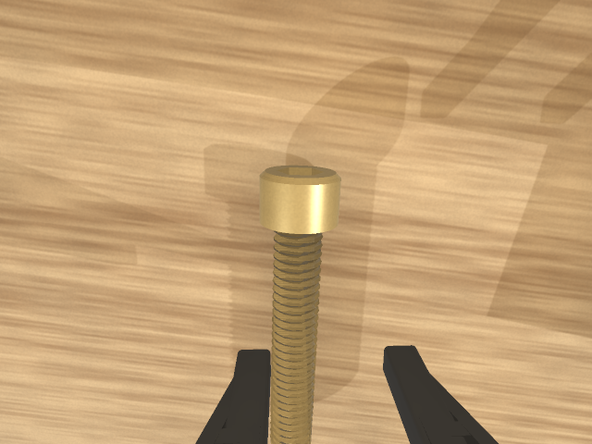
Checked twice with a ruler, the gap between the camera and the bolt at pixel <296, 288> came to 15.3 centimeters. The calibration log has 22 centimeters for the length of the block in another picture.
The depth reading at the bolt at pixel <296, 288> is 15.3 centimeters.
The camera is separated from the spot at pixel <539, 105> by 15.5 centimeters.
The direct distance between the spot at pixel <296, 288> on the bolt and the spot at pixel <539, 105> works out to 11.8 centimeters.
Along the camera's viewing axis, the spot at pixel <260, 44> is 14.9 centimeters out.
